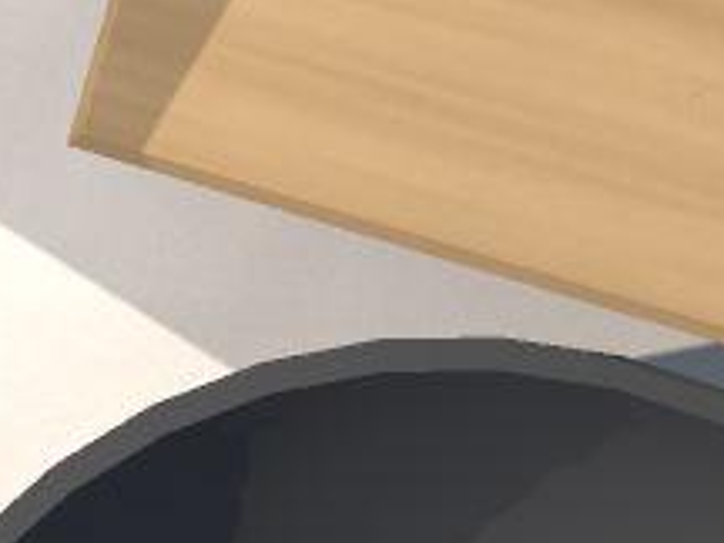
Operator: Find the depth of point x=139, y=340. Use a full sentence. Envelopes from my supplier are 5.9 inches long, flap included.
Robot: Point x=139, y=340 sits 7.9 inches from the camera.
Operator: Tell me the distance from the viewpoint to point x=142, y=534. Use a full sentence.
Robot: The distance from the camera to point x=142, y=534 is 7.2 inches.
